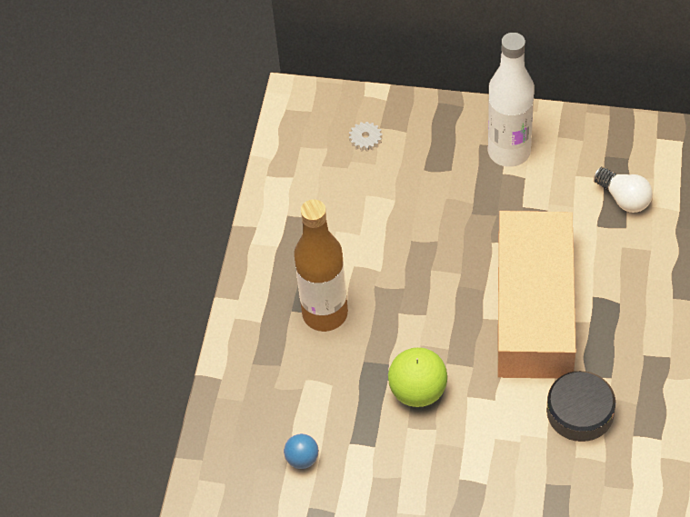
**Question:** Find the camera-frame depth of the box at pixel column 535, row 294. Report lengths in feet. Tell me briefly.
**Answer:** It's roughly 7.4 feet from the lens.

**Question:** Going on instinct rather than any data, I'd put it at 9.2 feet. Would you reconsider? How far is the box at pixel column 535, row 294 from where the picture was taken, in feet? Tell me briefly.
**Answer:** Looks like 7.4 feet.

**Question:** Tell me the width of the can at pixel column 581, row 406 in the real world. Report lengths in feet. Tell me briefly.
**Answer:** Probably around 0.3 feet.

